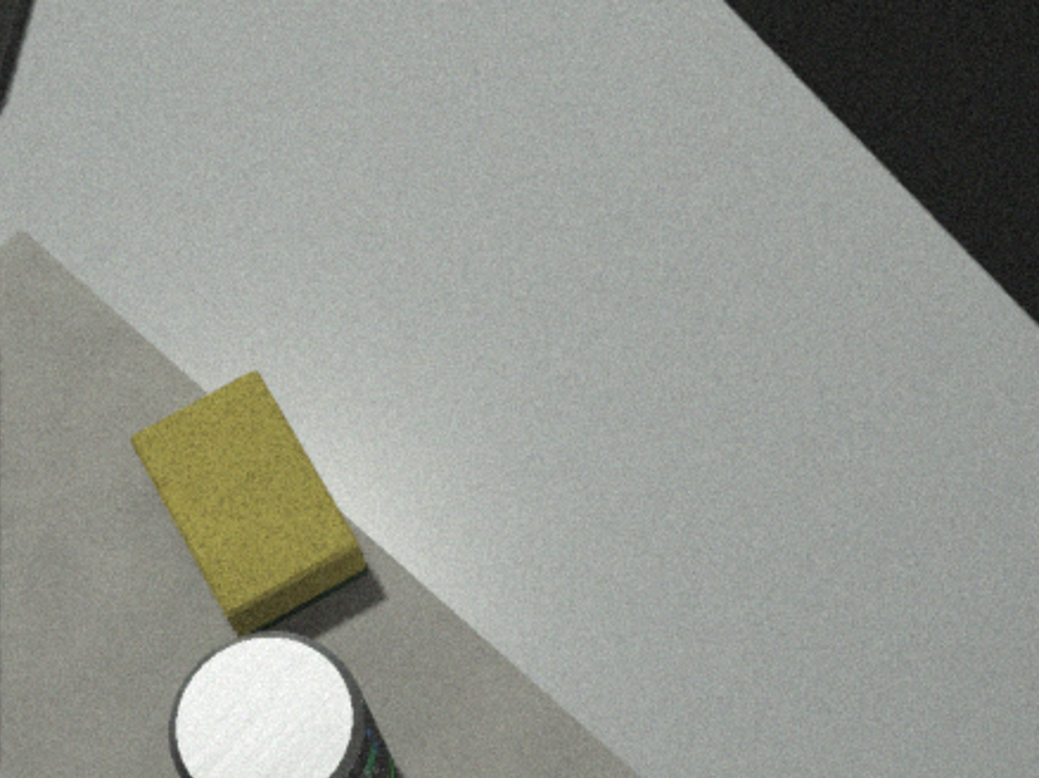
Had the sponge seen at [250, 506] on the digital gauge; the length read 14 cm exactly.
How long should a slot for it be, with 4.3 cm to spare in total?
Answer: 18.3 cm.
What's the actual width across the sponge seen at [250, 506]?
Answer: 8.6 cm.
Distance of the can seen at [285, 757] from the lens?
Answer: 104.7 cm.
